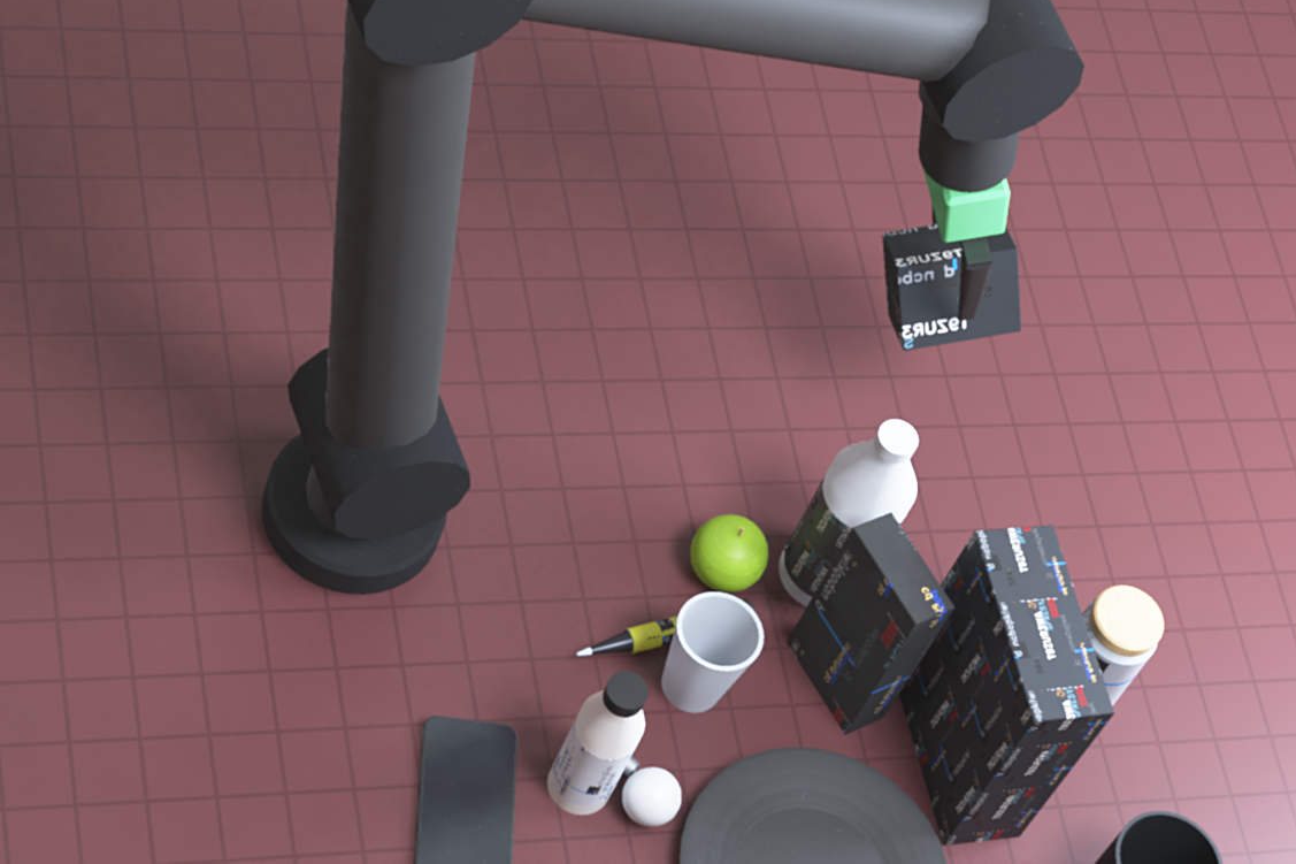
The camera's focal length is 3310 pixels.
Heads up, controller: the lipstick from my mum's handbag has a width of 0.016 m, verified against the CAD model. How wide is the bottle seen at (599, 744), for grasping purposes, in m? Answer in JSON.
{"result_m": 0.05}

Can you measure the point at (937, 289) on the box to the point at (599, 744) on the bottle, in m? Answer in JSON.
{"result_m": 0.44}

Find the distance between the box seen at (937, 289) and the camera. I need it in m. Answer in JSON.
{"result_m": 2.5}

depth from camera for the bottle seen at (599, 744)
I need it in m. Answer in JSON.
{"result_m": 2.33}

